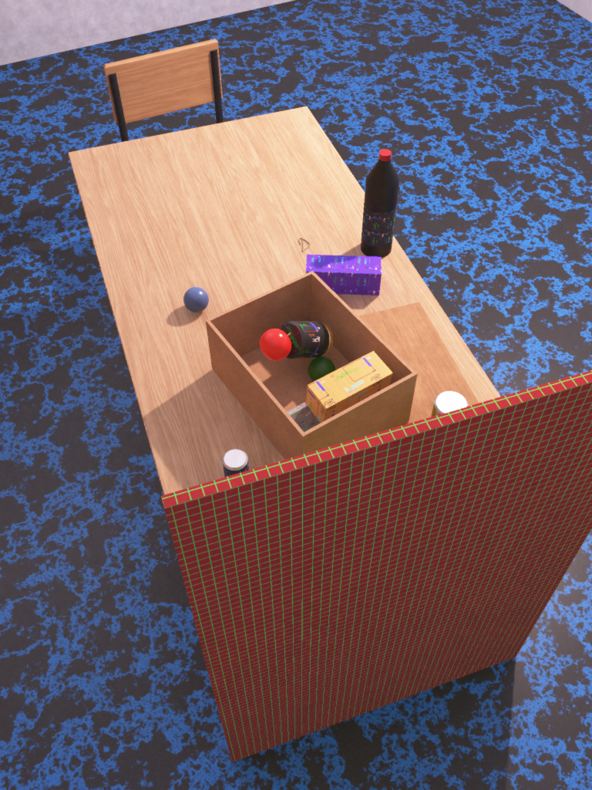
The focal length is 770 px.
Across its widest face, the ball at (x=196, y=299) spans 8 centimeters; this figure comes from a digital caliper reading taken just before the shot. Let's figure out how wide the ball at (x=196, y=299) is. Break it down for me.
True size ≈ 8.0 cm (your figure)
So the width is 8.0 cm.
